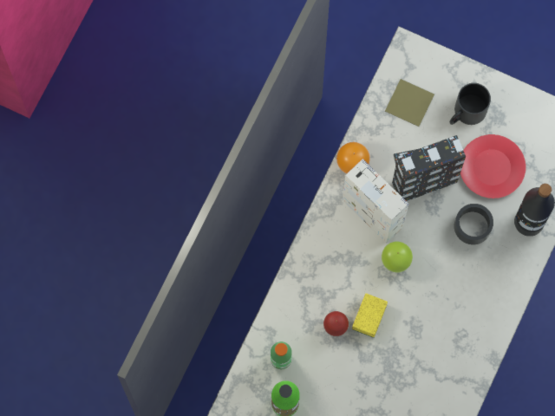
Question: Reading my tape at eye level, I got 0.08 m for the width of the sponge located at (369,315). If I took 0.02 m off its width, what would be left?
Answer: 0.06 m.

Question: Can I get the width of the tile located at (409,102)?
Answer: 0.12 m.

